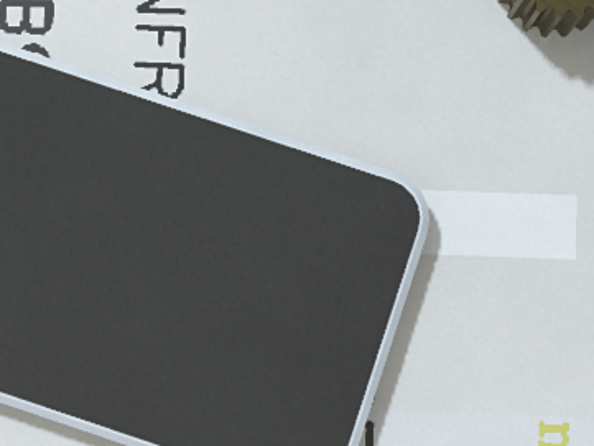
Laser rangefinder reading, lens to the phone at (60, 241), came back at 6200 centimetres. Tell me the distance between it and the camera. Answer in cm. That 6200 centimetres doesn't fit this picture. I'd estimate 39.8 centimetres.
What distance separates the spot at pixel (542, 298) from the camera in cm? 40.8 centimetres
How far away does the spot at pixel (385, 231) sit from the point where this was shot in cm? 40 centimetres
